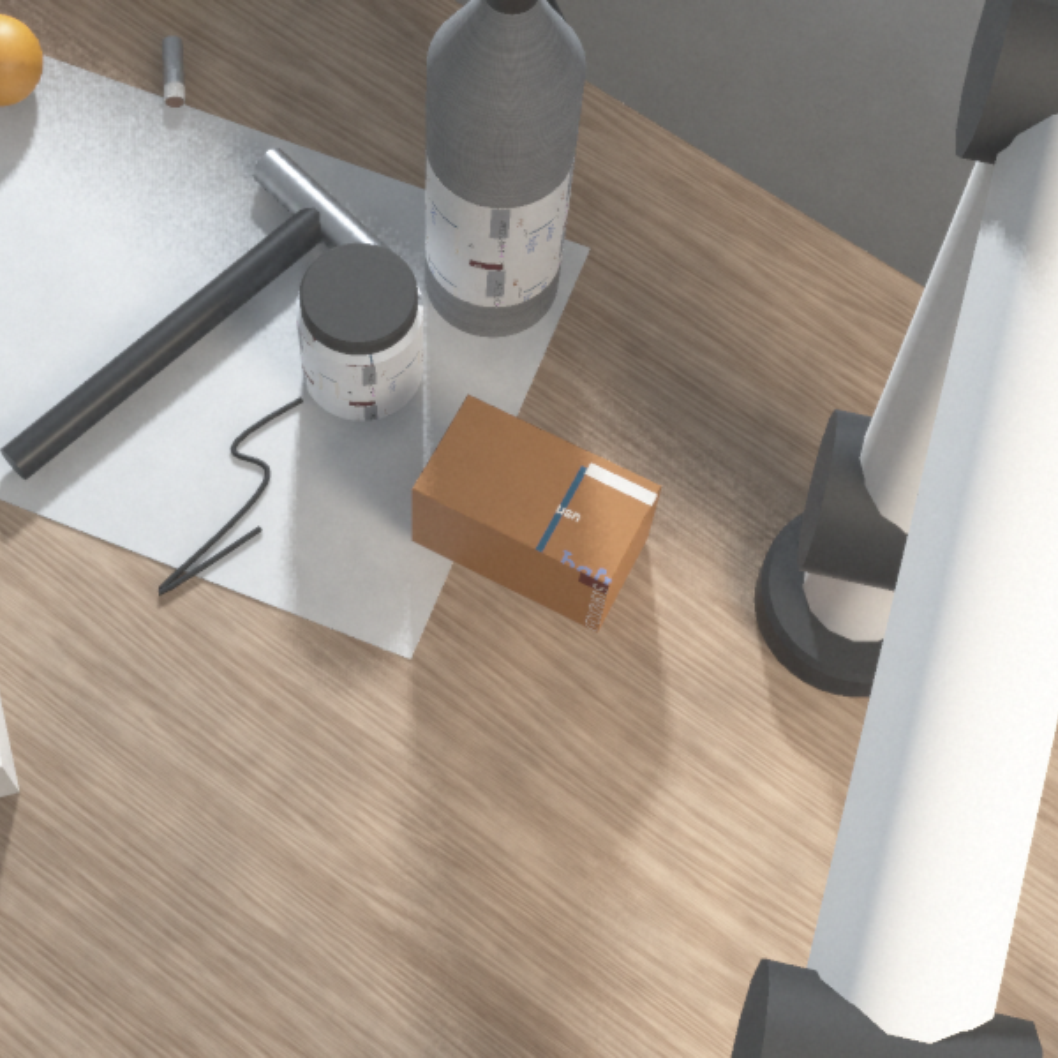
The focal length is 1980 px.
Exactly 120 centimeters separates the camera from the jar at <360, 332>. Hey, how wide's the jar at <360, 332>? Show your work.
Distance ~ 120.0 cm (given)
Opposite edges: (298, 332), (422, 332)
Size in pixels = 422 - 298 = 124 px
Real size = distance * size in pixels / focal length = 120.0 * 124 / 1980 = 7.5 cm
